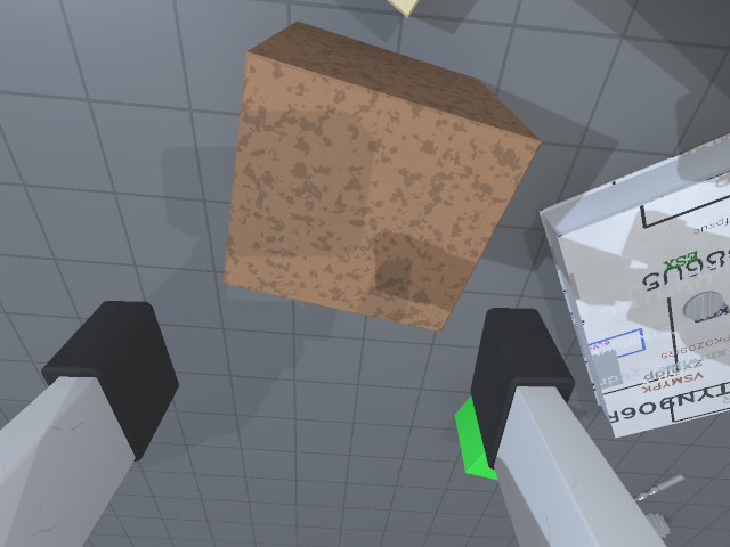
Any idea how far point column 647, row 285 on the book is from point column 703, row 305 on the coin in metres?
0.037 m.

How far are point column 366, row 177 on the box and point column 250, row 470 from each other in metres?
0.373 m.

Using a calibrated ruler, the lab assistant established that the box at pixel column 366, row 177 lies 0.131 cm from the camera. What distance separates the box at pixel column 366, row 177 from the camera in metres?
Roughly 0.131 m. The 0.131 cm figure must have the wrong number or unit.

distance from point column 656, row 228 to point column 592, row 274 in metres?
0.037 m.

